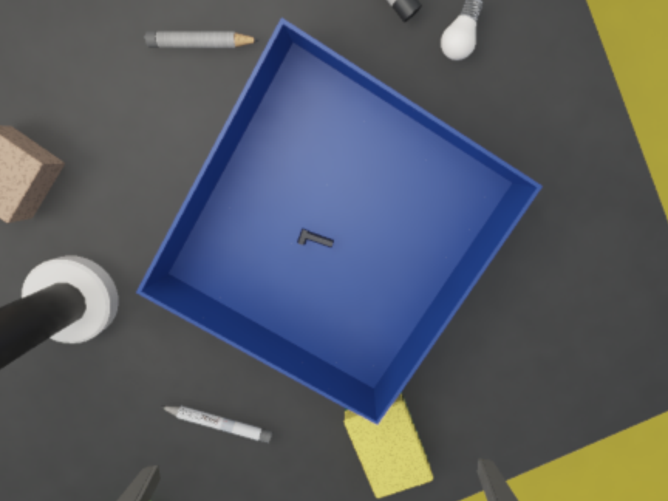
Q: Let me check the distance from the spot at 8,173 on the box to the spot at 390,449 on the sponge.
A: ~46.5 centimeters
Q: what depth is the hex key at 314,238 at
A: ~46.9 centimeters
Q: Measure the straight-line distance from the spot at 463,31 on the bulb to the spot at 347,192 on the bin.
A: ~17.9 centimeters
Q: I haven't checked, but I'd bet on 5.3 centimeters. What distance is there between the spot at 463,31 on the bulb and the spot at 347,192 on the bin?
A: ~17.9 centimeters
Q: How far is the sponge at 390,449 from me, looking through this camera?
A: ~49.6 centimeters
